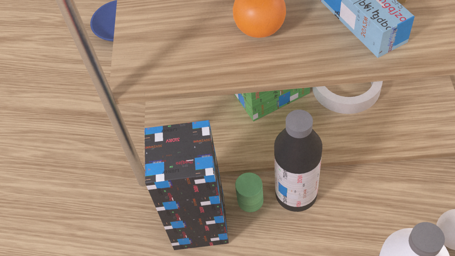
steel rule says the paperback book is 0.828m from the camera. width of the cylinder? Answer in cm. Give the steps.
Depth ≈ 71.8 cm
Opposite edges: (236, 193), (262, 191)
Apparent size = √((262 − 236)² + (193 − 191)²) = 26 px
Focal length ≈ 560 px
True size = depth × apparent size ÷ focal length = 71.8 × 26 ÷ 560 = 3.3 cm
